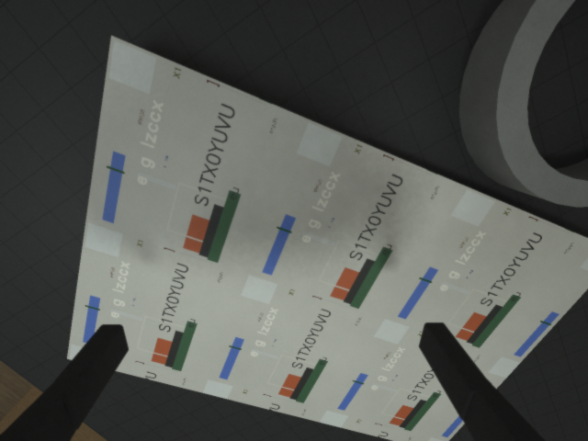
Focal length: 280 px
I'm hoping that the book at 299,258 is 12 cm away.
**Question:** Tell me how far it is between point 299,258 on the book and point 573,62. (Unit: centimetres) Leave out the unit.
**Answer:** 14.6

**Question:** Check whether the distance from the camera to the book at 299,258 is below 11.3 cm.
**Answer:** No

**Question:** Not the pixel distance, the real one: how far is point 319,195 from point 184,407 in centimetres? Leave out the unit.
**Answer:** 18

